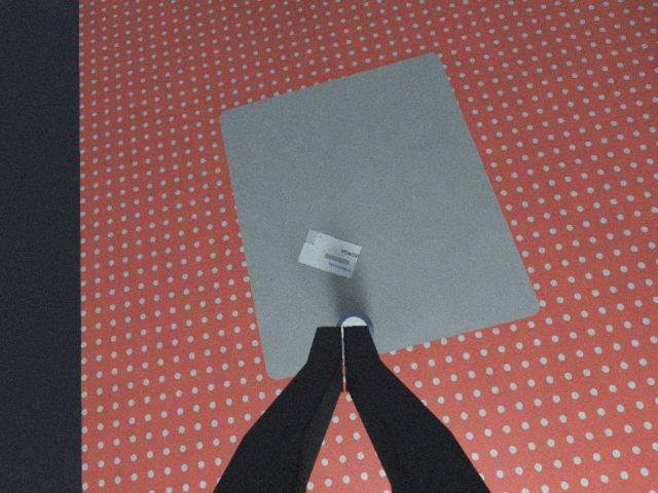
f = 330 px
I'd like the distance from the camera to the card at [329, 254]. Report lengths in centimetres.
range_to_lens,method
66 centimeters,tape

The camera is 66 centimeters from the card at [329, 254].

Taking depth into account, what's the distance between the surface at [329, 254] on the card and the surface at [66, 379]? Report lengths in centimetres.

Straight line: 175.2 centimeters.

